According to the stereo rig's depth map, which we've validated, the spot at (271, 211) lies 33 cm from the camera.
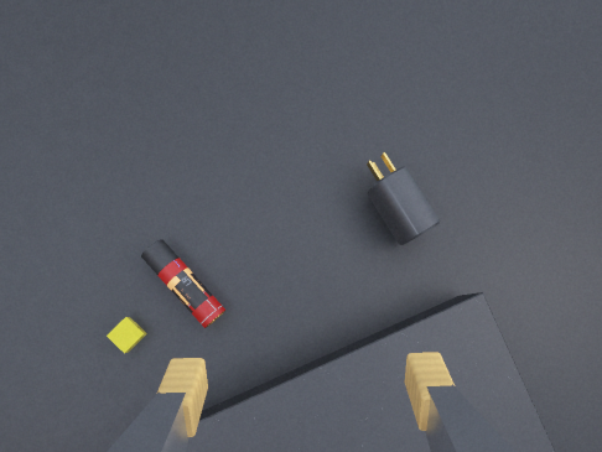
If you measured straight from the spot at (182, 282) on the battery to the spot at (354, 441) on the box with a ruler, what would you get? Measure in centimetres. 15
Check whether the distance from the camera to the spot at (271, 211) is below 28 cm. Nope.
